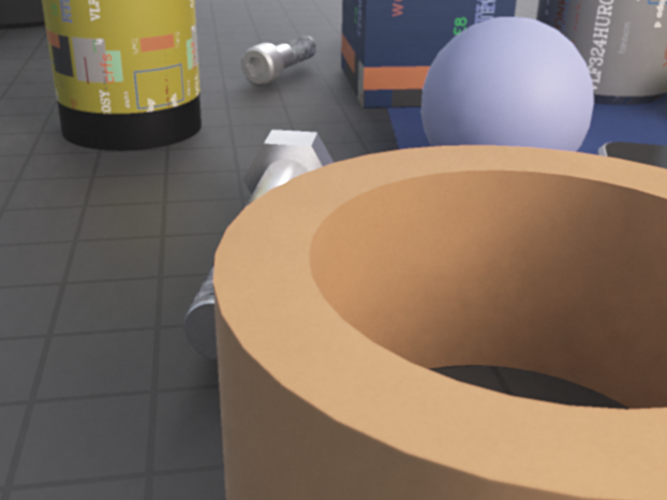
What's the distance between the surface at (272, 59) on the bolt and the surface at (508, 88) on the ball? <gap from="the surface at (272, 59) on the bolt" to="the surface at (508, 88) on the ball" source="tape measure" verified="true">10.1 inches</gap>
10.1 inches
